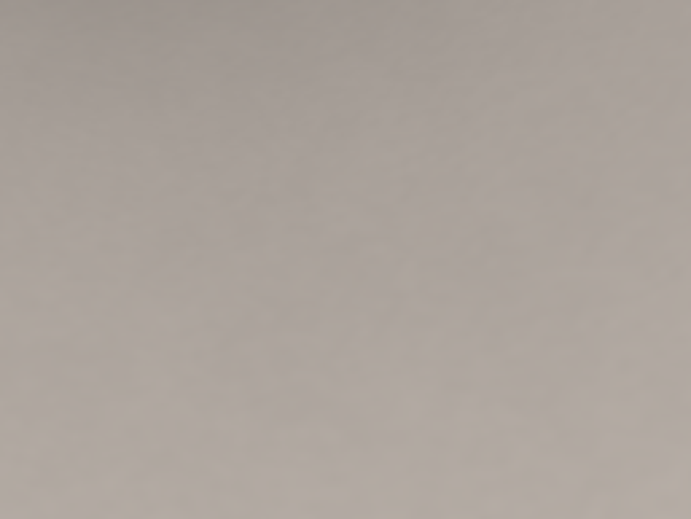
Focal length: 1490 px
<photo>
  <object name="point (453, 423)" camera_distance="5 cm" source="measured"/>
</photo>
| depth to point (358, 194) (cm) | 6 |
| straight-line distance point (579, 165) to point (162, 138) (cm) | 2 |
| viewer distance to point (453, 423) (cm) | 5 |
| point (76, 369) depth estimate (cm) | 5 |
